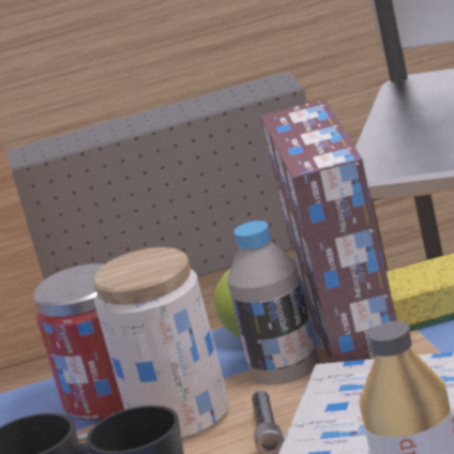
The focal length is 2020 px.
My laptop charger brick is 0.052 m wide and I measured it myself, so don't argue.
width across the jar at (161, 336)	0.1 m.
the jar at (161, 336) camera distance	1.7 m.
